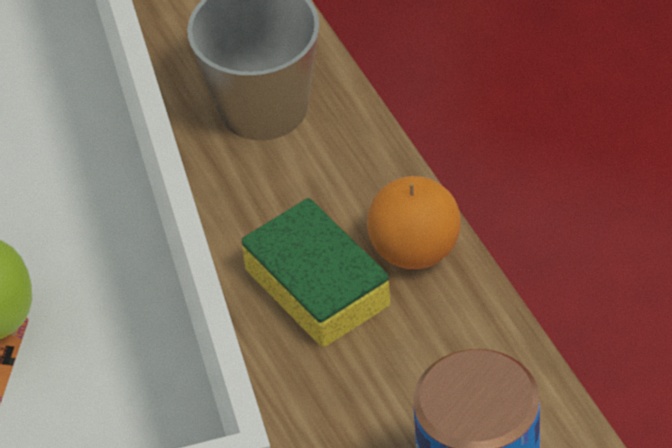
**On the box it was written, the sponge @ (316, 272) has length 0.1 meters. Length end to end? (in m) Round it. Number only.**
0.1

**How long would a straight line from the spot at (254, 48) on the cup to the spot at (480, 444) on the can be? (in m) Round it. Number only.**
0.5

